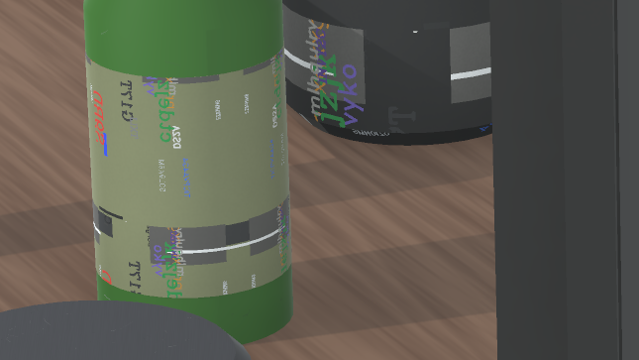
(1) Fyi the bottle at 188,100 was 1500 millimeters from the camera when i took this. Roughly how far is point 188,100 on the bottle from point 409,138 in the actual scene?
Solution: ~186 millimeters
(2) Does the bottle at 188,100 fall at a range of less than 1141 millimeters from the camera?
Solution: no
